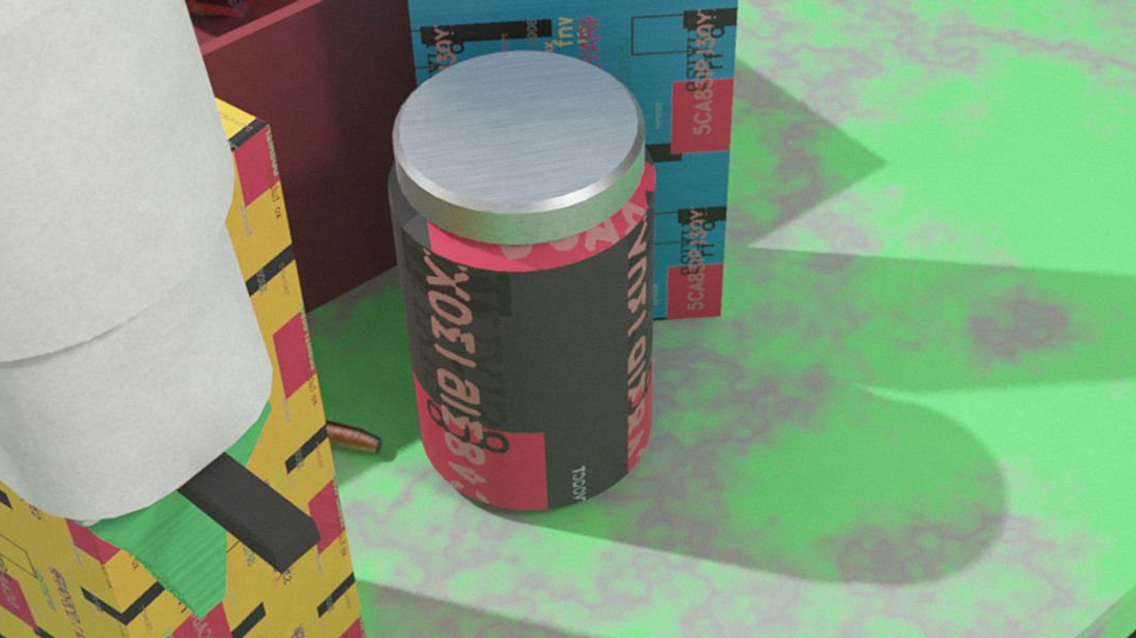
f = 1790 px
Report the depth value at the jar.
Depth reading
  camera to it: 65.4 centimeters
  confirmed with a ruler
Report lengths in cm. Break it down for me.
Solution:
Distance = 65.4 cm (from the question)
No estimate is needed, so the answer is 65.4 cm.
